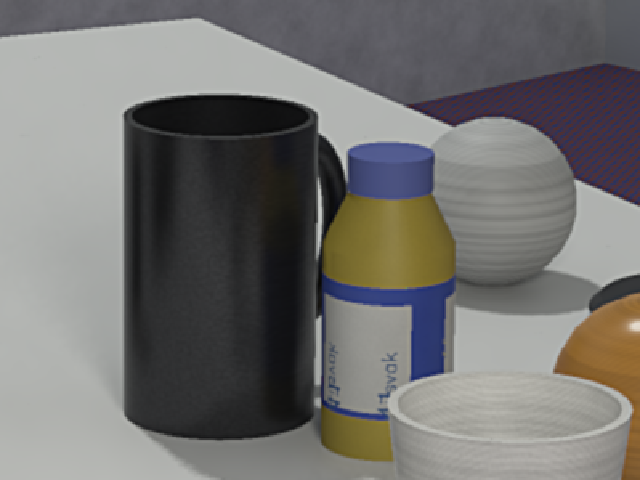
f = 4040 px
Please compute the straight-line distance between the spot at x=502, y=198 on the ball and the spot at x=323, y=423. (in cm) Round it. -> 20cm
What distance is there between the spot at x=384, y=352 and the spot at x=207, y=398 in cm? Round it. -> 7cm
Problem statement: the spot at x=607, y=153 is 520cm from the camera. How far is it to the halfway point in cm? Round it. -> 260cm
